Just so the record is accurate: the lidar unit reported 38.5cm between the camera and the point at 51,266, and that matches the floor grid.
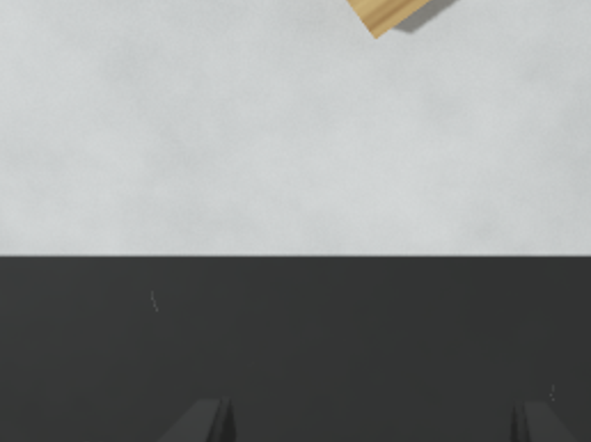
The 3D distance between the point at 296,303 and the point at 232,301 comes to 3cm.
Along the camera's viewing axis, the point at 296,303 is 38cm out.
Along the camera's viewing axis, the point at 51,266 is 38.5cm out.
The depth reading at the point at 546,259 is 35.3cm.
